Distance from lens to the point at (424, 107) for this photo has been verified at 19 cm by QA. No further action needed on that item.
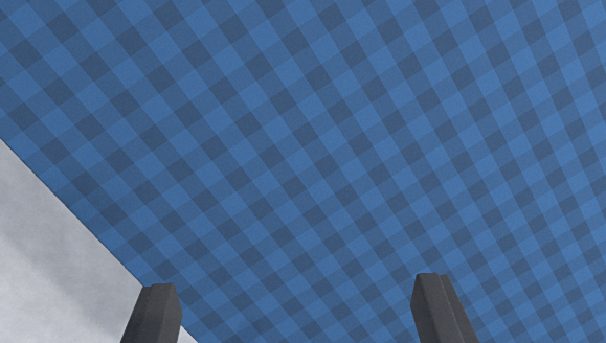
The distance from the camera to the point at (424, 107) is 19 cm.
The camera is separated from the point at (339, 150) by 19.3 cm.
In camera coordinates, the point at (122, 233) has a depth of 19.5 cm.
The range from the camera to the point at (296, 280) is 21.5 cm.
